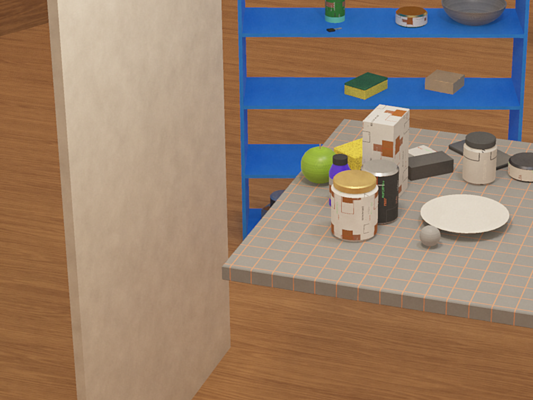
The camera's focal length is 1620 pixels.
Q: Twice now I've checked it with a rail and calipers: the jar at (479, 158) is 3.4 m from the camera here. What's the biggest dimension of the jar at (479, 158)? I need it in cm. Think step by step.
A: Distance = 340.0 cm (given)
Edge pixels: (478, 185), (481, 131)
Size in the image = √((481 − 478)² + (185 − 131)²) = 54 px
Actual size = distance × size in the image / focal length = 340.0 × 54 / 1620 = 11.3 cm
